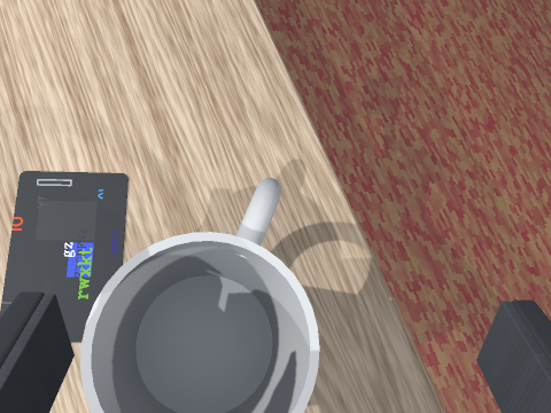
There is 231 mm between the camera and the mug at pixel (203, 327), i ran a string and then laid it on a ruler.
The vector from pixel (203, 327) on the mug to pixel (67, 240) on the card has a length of 86 mm.
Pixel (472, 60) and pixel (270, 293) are 1627 mm apart.
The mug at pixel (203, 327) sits 231 mm from the camera.
